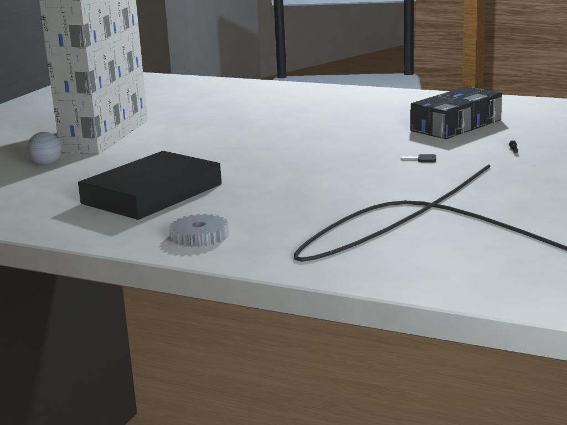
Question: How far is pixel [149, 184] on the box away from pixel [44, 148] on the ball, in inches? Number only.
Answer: 8.6

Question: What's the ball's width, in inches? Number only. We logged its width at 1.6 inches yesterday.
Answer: 1.6

